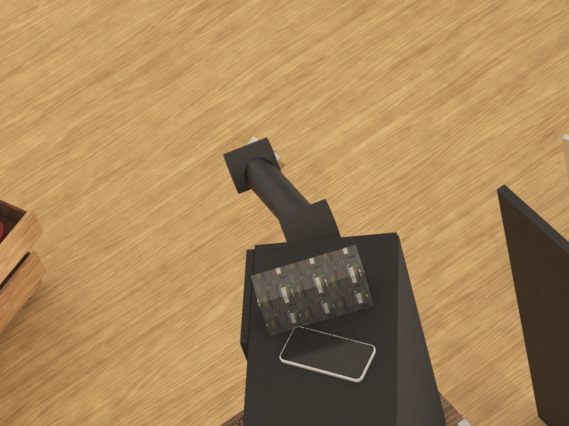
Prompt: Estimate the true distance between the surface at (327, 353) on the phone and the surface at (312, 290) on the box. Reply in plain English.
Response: Roughly 0.11m.

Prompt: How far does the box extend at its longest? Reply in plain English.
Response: 0.18m, roughly.

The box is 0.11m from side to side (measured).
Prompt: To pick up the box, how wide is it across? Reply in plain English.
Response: 0.11m

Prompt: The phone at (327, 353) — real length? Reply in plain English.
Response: It's 0.15m long.

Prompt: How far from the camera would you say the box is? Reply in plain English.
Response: The depth is 3.09m.

